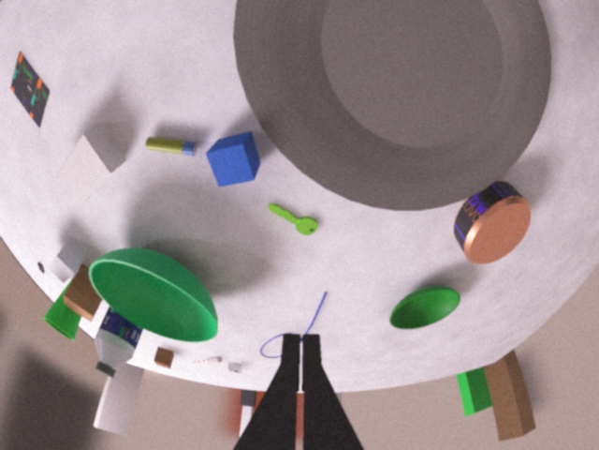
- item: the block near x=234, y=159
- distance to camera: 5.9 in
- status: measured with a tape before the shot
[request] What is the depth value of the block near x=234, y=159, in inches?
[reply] 5.9 in
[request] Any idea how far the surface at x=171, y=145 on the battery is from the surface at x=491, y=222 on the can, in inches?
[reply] 10.6 in
